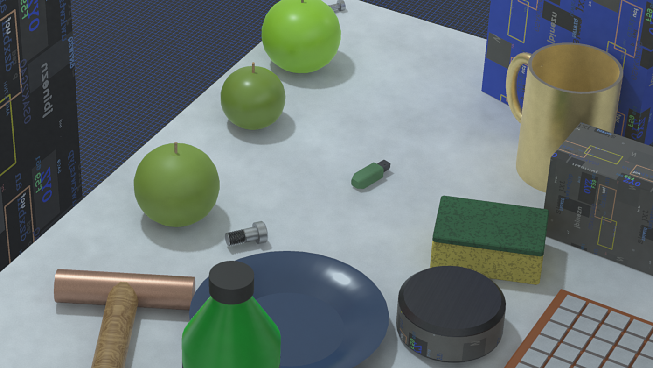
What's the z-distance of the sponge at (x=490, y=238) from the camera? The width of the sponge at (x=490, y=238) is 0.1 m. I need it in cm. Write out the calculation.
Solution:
Actual span = 10.0 cm (from the question)
Edges: (433, 232), (544, 247)
Span in pixels = √((544 − 433)² + (247 − 232)²) = 112 px
Focal length ≈ 1730 px
Distance from the camera = focal length × actual span / span in pixels = 1730 × 10.0 / 112 = 154.5 cm
